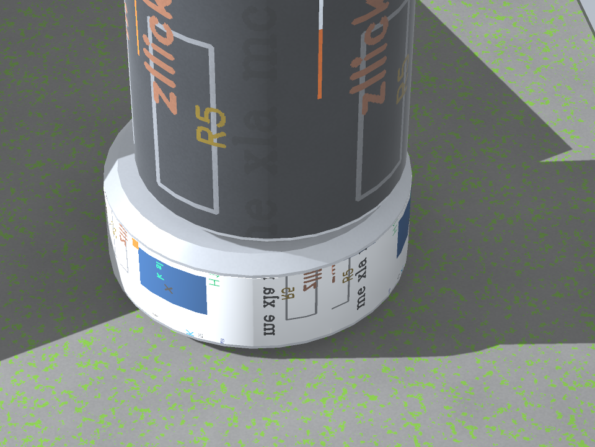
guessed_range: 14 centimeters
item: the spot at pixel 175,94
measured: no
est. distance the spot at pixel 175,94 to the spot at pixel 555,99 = 17.1 centimeters
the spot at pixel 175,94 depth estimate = 47.1 centimeters
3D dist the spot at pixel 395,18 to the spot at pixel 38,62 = 18.3 centimeters
